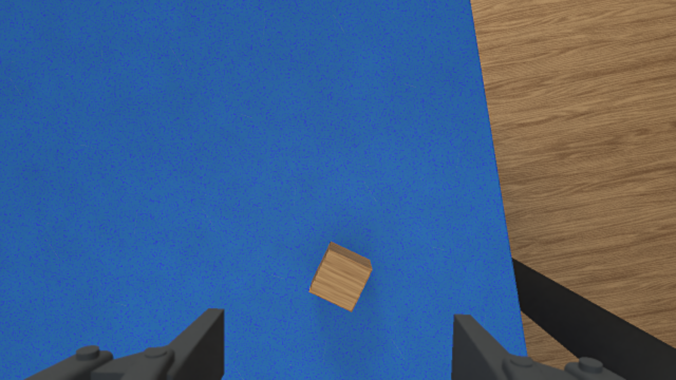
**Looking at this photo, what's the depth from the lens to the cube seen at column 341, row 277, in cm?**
39.8 cm

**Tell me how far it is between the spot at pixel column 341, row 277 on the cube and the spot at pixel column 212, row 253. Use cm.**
14.3 cm

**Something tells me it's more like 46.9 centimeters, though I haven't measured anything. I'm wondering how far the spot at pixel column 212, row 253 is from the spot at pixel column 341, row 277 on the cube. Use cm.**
14.3 cm

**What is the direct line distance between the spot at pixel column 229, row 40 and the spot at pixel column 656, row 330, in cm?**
138.8 cm

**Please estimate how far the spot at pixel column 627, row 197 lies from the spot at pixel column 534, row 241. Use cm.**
28.1 cm

